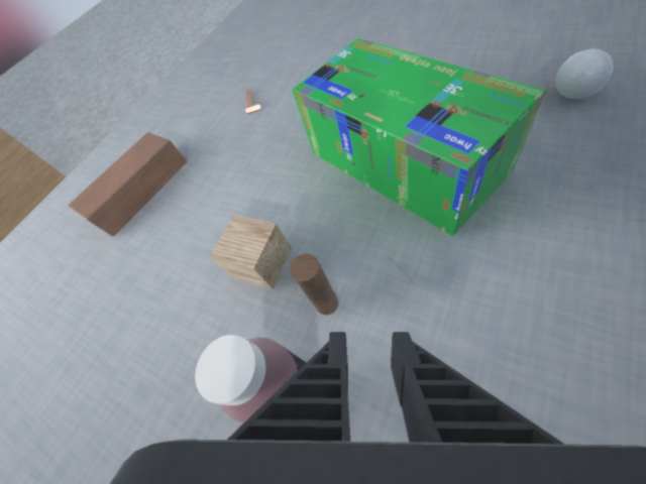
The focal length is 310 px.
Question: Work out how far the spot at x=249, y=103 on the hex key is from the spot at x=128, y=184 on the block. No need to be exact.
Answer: That's roughly 0.19 metres.

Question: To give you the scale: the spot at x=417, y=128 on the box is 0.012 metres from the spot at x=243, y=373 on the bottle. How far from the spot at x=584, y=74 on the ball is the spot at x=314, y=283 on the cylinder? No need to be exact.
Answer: Around 0.32 metres.

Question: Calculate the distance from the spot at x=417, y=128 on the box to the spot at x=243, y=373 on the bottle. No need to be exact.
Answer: I think there's been a mix-up: it looks like 0.2 metres, not 0.012 metres.

